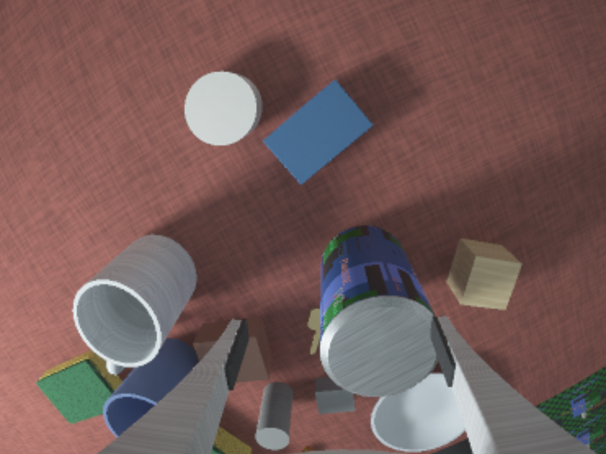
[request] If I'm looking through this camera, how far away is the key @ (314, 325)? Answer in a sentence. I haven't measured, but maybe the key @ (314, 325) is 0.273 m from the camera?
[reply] Seen from the camera, the key @ (314, 325) lies at a depth of 0.339 m.
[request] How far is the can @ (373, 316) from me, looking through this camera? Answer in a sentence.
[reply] In camera coordinates, the can @ (373, 316) has a depth of 0.2 m.
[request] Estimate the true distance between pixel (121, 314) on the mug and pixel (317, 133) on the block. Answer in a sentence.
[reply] The straight-line distance between pixel (121, 314) on the mug and pixel (317, 133) on the block is 0.205 m.
